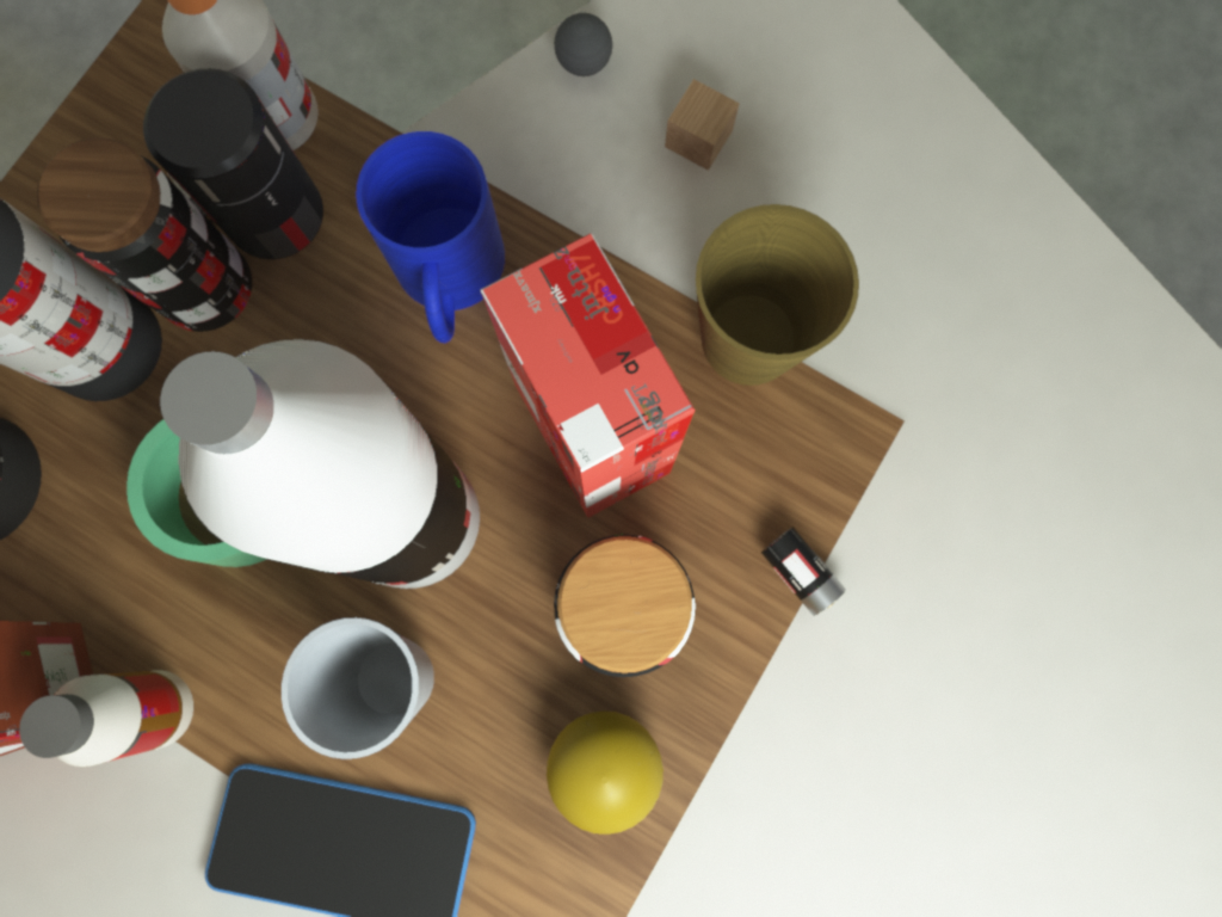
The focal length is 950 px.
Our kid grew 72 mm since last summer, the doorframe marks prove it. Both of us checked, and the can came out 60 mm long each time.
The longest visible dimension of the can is 60 mm.
